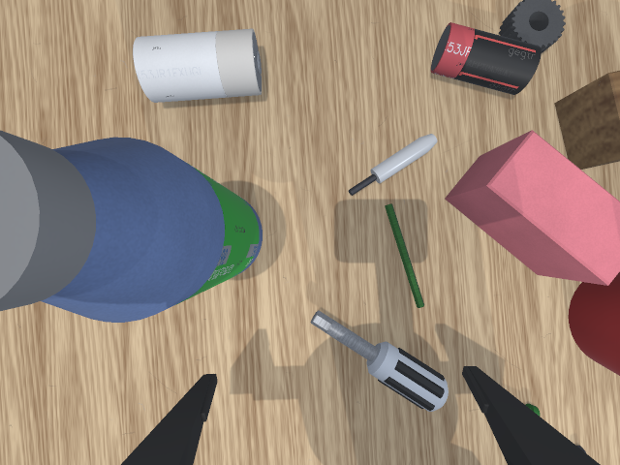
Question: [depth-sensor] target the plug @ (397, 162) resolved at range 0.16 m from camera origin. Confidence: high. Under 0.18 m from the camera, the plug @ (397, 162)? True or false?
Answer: True.

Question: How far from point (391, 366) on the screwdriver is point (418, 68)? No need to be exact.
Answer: 0.14 m.

